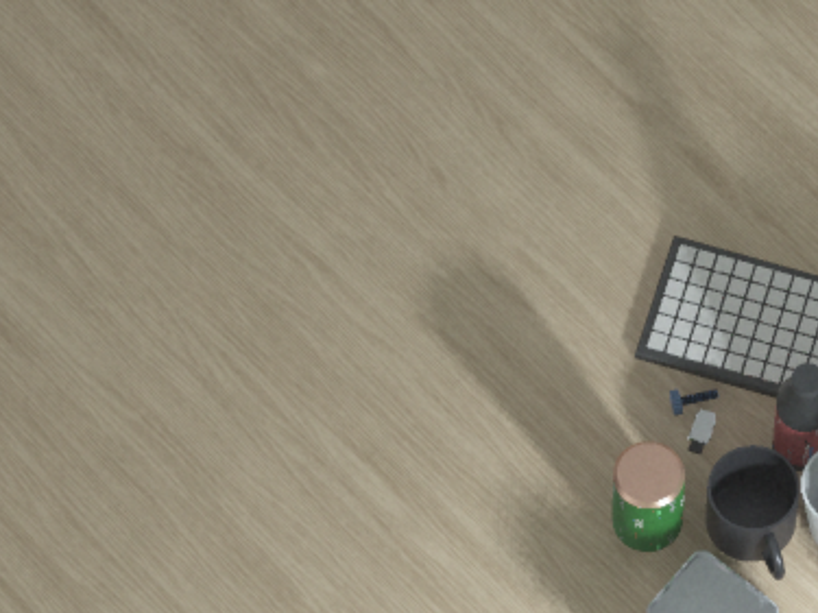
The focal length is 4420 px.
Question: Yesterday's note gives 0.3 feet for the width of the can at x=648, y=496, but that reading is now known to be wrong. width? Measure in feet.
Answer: Around 0.2 feet.

